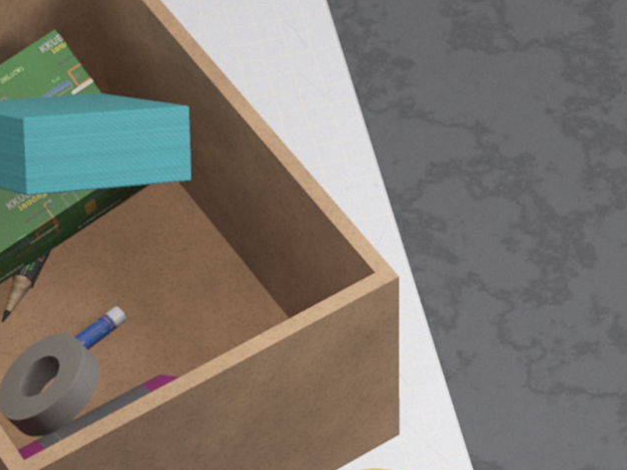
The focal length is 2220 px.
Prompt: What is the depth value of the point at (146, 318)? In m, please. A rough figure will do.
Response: About 1.5 m

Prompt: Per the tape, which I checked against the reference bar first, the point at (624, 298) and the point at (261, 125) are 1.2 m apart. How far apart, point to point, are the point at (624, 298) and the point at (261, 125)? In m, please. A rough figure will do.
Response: 1.2 m

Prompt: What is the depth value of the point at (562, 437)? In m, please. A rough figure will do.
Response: About 2.5 m

